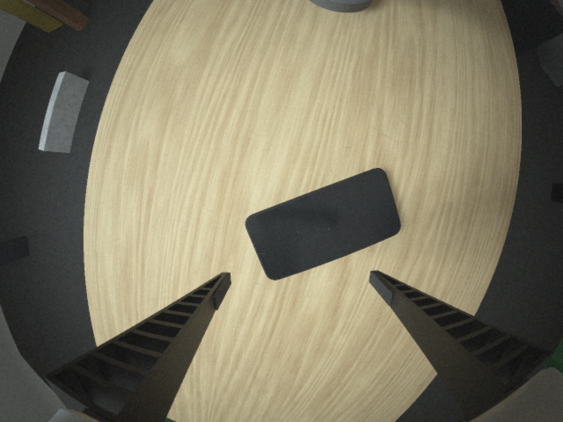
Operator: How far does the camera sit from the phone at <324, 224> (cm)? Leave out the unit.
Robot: 20.3
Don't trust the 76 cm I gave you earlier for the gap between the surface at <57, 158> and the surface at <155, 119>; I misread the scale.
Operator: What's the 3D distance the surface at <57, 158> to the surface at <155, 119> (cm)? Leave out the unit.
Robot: 157.6
